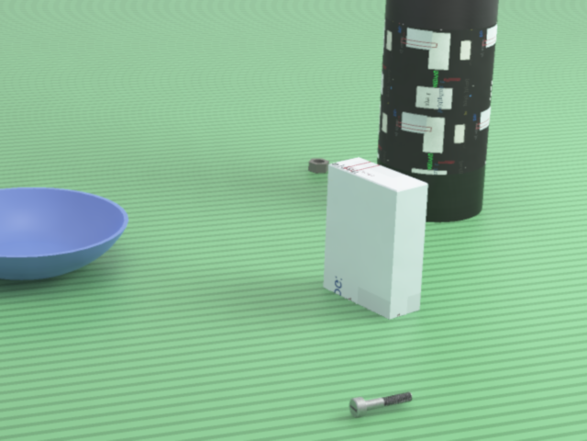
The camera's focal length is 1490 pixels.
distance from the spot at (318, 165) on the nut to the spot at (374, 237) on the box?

approx. 0.302 meters

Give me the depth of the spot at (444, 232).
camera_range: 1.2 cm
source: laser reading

About 1.162 meters, going by the photo. Is 1.2 cm a typo?

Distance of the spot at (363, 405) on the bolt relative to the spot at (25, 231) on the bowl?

approx. 0.364 meters

